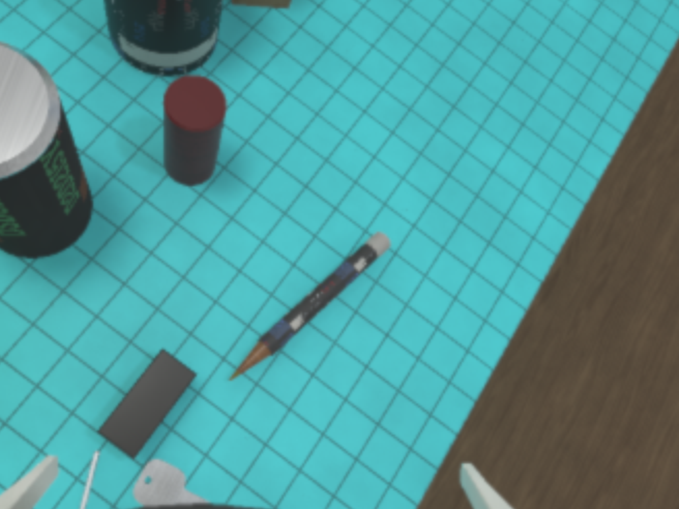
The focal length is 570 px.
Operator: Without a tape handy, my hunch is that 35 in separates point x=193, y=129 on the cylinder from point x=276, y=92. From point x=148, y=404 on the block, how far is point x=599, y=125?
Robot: 15.5 in.
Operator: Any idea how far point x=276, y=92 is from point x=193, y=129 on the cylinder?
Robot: 4.8 in.
